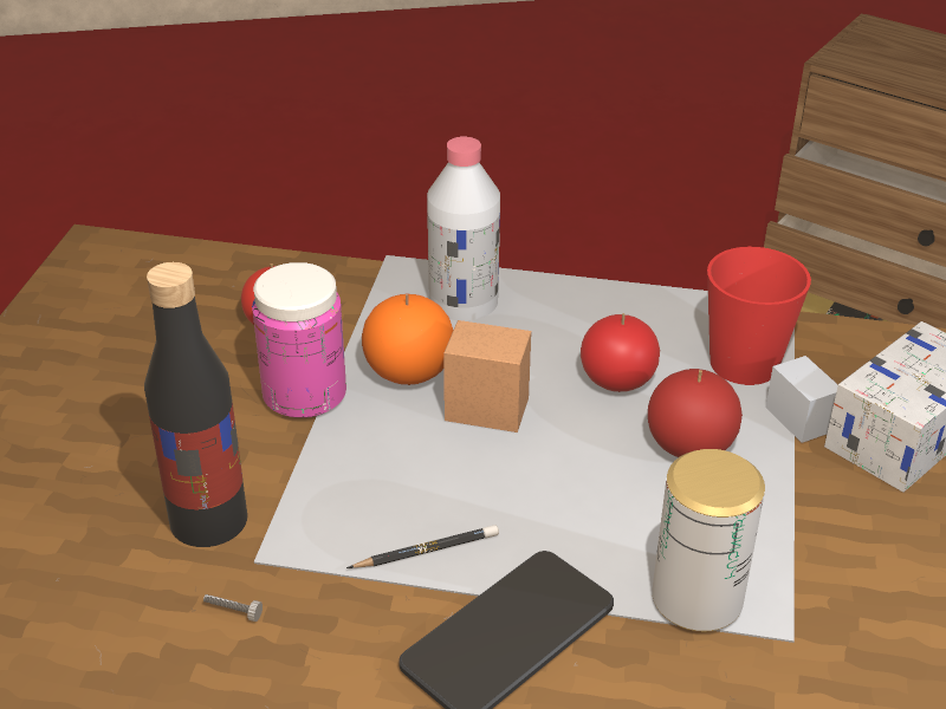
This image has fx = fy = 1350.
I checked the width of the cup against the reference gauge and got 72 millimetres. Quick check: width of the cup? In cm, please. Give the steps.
Real size = 7.2 cm (your figure)
No estimate is needed, so the answer is 7.2 cm.
